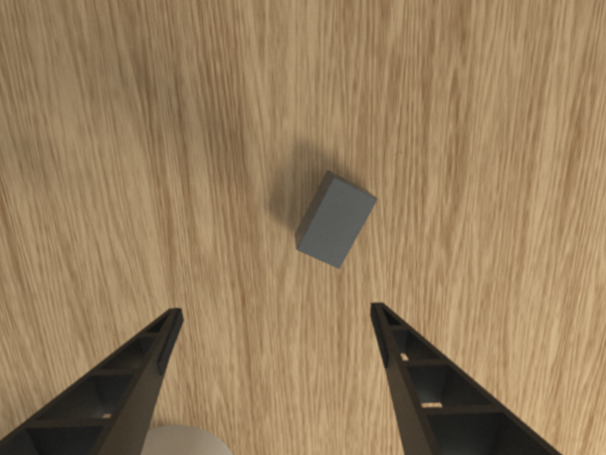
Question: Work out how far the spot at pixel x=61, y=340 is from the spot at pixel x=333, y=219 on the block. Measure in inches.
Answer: About 7.6 inches.

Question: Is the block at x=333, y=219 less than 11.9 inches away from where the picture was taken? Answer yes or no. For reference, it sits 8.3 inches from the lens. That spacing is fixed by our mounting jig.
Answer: Yes.

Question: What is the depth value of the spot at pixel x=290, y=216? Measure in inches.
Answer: About 9.4 inches.

